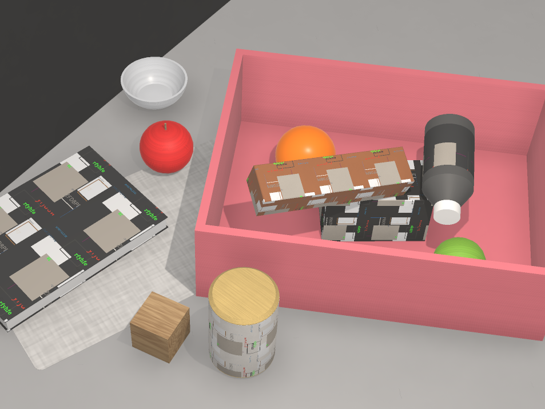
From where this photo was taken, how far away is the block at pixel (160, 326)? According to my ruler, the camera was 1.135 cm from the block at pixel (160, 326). I think there's been a mix-up: it looks like 1.135 meters, not 1.135 cm.
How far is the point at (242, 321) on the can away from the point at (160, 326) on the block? 0.112 meters.
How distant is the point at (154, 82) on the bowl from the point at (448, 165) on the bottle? 0.461 meters.
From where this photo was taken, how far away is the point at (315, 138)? 1.288 meters.
